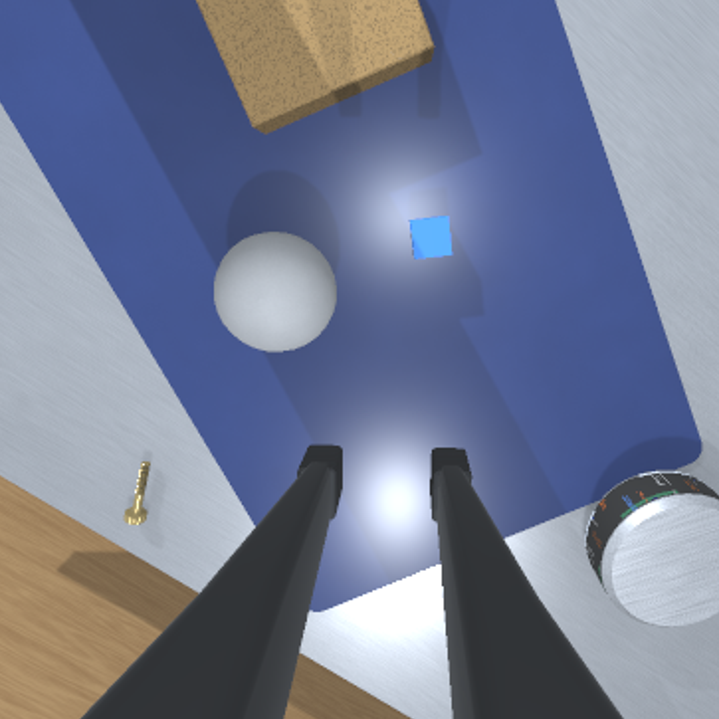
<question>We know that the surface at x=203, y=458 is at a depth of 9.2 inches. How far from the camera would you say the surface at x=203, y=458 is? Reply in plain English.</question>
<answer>I'll go with the given 9.2 inches.</answer>
